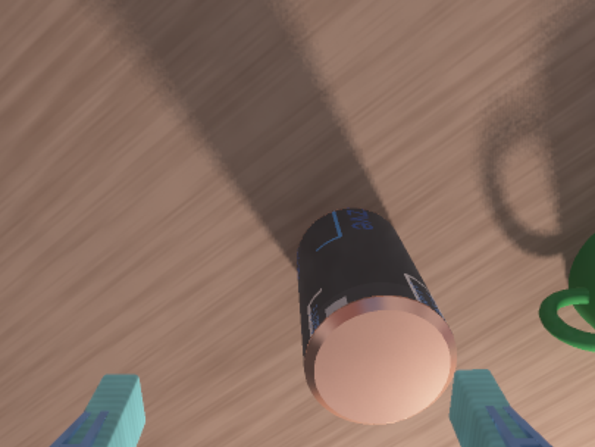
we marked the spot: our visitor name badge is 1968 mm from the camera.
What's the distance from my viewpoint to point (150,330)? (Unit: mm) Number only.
352
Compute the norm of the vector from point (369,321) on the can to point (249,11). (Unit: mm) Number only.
175
